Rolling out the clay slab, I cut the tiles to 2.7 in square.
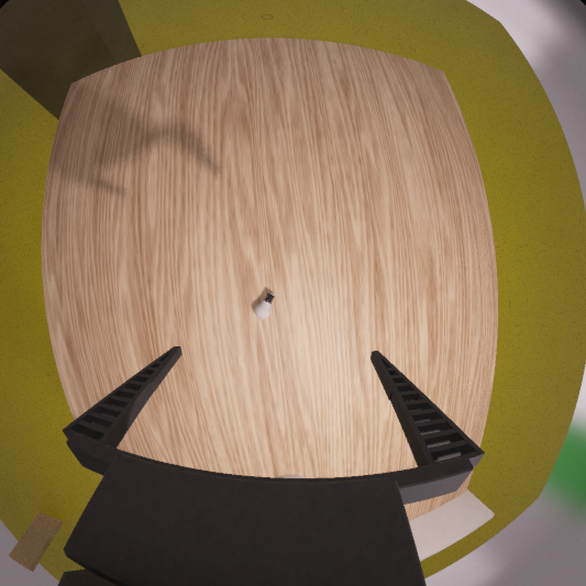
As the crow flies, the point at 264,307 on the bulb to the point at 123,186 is 12.3 in.
